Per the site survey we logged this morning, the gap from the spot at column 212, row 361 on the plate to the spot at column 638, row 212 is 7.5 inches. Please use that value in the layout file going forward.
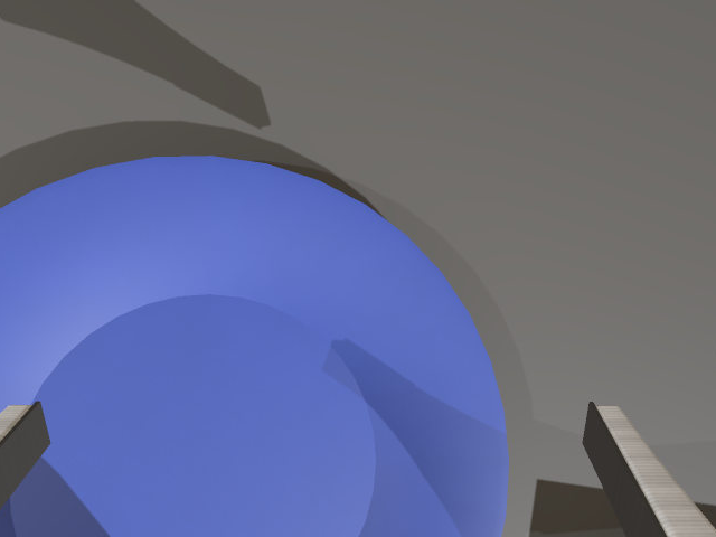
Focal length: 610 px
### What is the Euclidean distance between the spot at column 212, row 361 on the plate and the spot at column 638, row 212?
Based on your figure, 7.5 inches.

